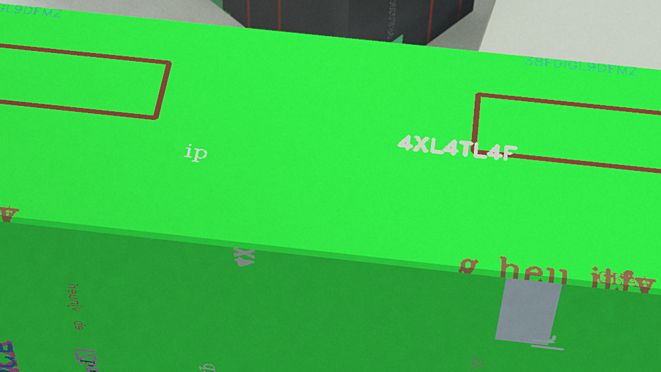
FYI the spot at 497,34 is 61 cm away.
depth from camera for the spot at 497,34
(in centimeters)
61 cm
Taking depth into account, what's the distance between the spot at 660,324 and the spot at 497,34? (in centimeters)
About 35 cm
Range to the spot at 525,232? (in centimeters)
About 27 cm
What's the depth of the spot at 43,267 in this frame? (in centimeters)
About 28 cm
